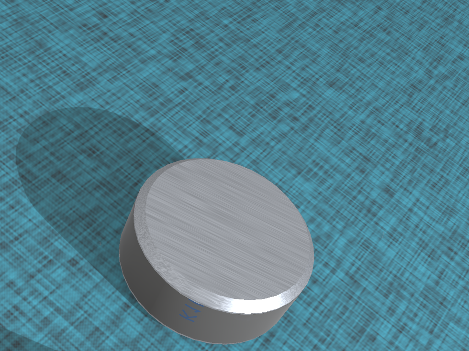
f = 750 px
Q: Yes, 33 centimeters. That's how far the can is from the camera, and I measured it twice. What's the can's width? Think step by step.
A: Distance from the camera ≈ 33.0 cm (your figure)
Opposite edges: (128, 216), (303, 288)
Apparent size = √((303 - 128)² + (288 - 216)²) = 189 px
Physical size = distance from the camera × apparent size / focal length = 33.0 × 189 / 750 = 8.3 cm
